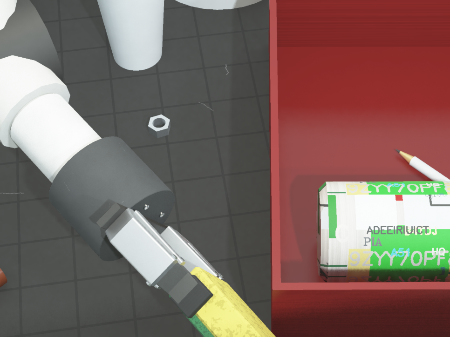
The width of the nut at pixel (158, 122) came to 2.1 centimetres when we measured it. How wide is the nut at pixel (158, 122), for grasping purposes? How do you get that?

Real size = 2.1 cm (given)
So the width is 2.1 cm.
